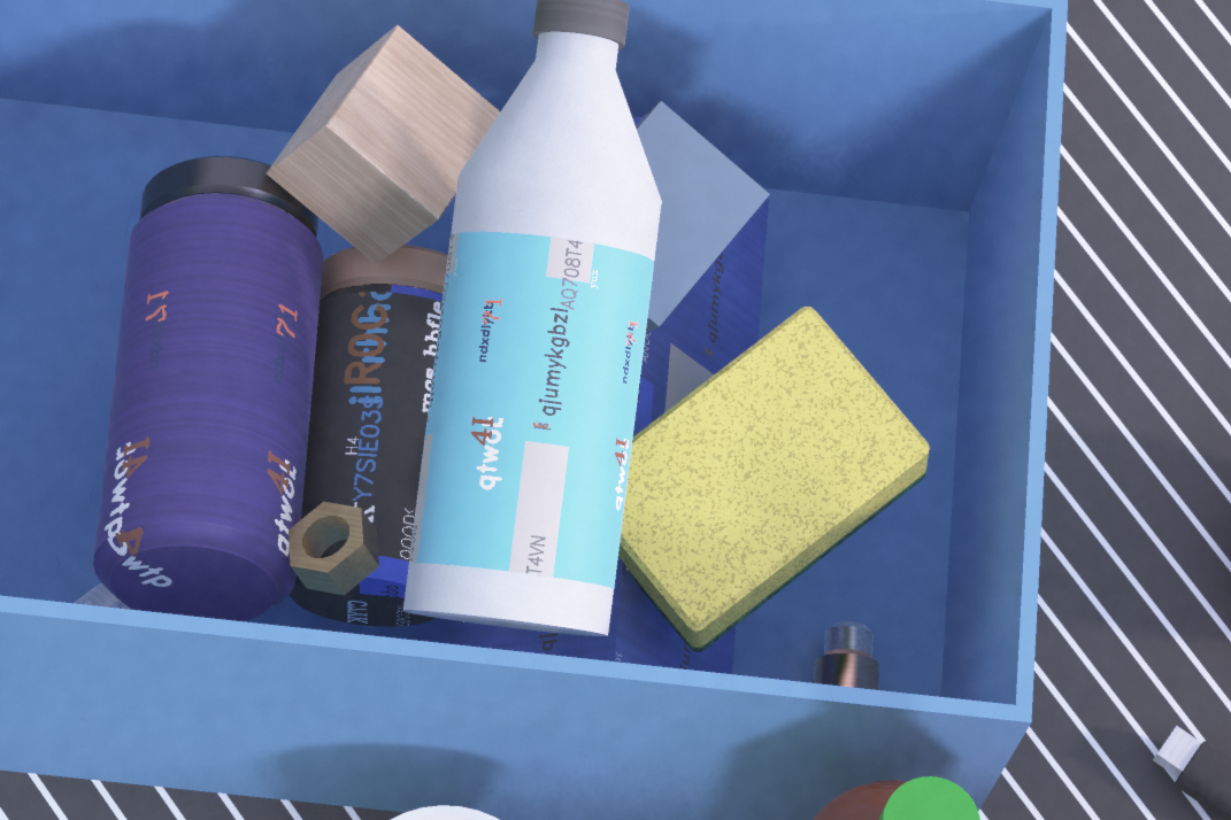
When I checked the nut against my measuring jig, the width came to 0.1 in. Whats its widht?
I think there's been a mix-up: it looks like 0.1 ft, not 0.1 in.
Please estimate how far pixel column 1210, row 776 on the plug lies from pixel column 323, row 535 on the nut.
1.1 ft.
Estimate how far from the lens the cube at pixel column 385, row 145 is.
4.7 ft.
